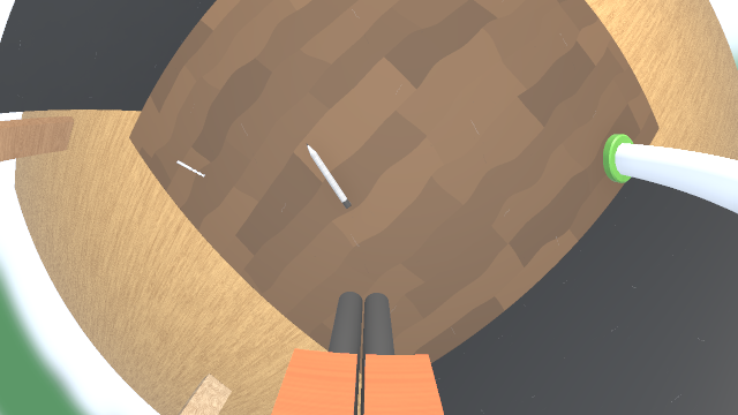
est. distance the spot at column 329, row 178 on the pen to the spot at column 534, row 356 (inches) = 20
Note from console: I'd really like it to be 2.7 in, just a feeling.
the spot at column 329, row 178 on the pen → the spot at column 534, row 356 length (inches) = 20
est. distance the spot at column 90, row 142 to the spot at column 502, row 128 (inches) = 105.2
